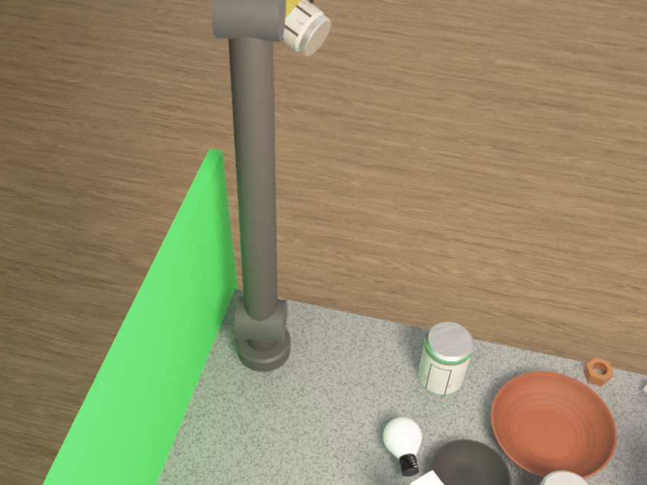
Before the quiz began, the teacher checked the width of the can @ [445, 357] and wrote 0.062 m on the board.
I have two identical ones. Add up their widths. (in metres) 0.124 m
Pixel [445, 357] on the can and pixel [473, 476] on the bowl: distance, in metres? 0.16 m
